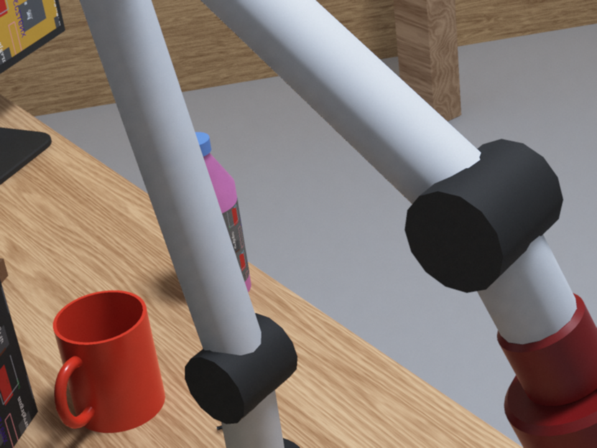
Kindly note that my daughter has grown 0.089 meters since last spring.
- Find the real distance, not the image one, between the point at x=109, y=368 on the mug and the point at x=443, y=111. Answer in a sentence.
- Between the point at x=109, y=368 on the mug and the point at x=443, y=111, the distance is 2.455 meters.
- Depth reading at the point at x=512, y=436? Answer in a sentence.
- The camera is separated from the point at x=512, y=436 by 2.251 meters.
